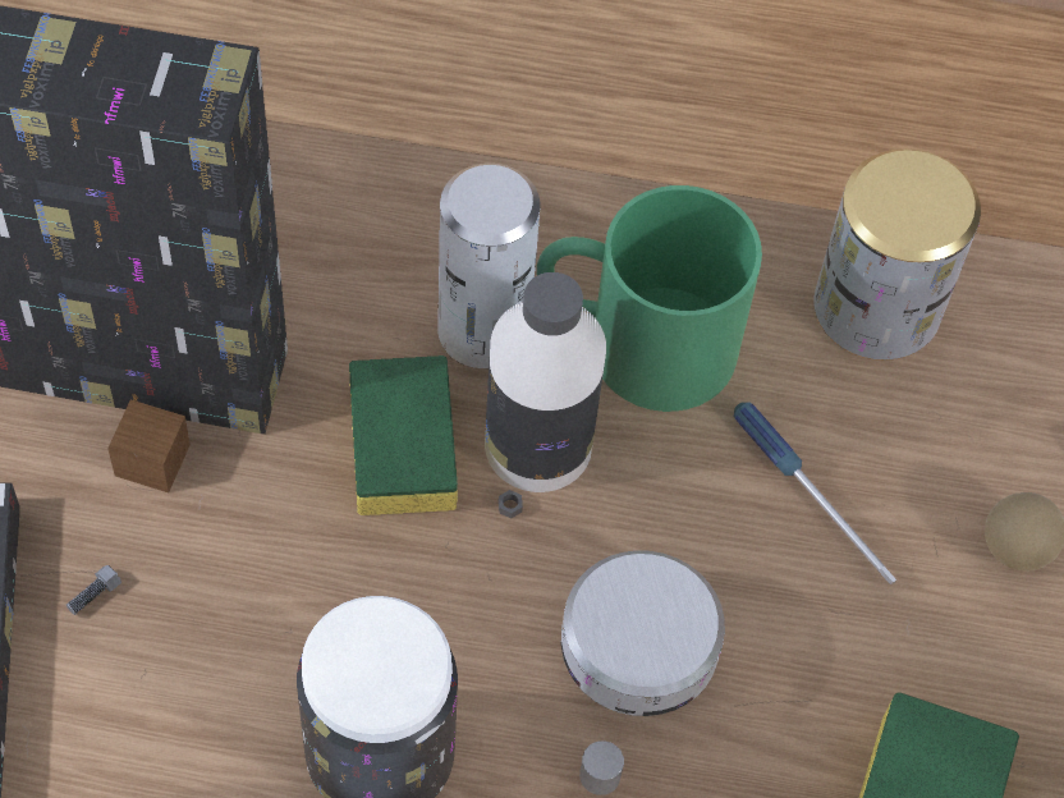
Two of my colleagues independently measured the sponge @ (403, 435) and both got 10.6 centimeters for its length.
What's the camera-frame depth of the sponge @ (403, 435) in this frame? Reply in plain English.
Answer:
The camera is 147.6 centimeters from the sponge @ (403, 435).
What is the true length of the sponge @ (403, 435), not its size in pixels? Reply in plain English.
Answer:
I'll go with the given 10.6 centimeters.
